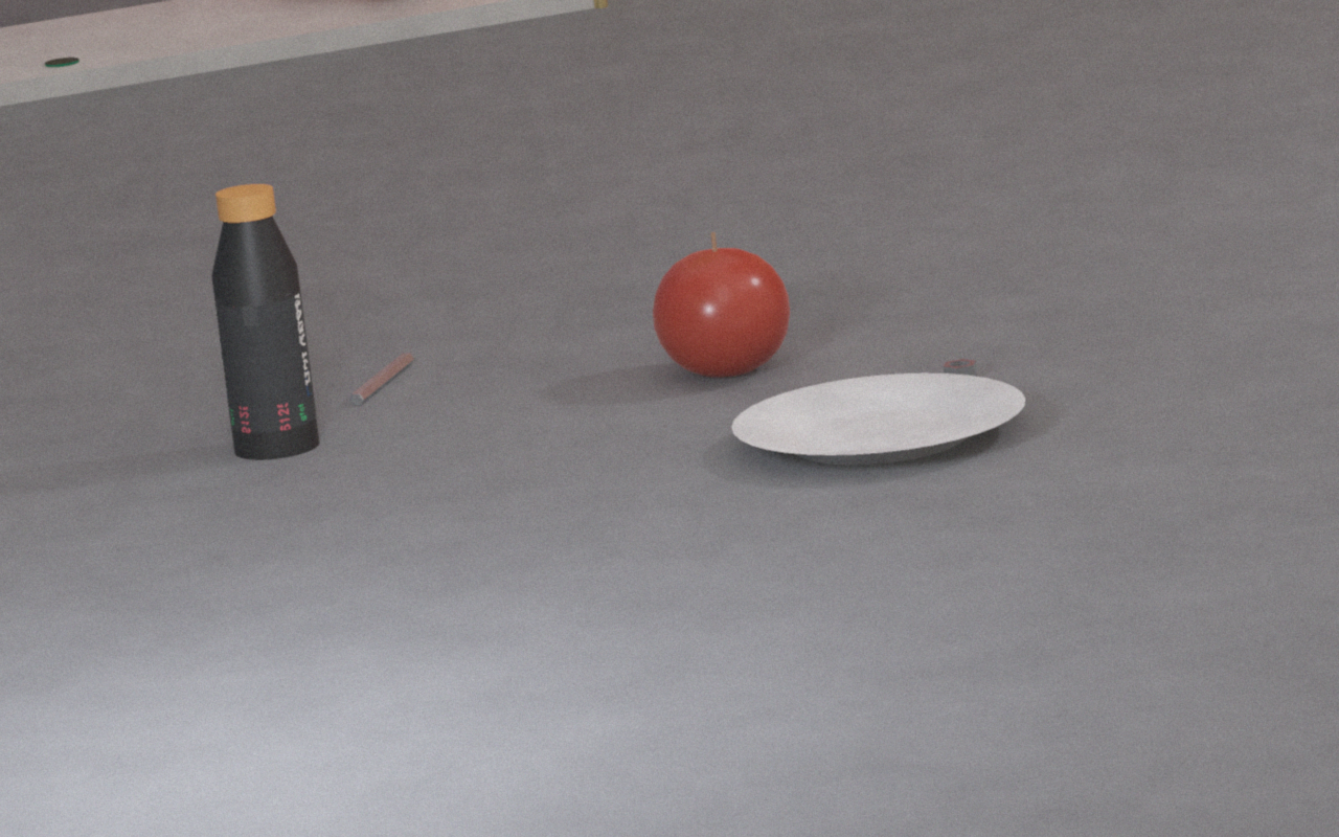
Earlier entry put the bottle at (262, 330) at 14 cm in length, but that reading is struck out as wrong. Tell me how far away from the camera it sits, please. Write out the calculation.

Real size ≈ 14.4 cm
Edge pixels: (243, 186), (278, 459)
Size in the image = √((278 - 243)² + (459 - 186)²) = 275 px
Focal length ≈ 5460 px
Depth = focal length × real size / size in the image = 5460 × 14.4 / 275 = 285.9 cm
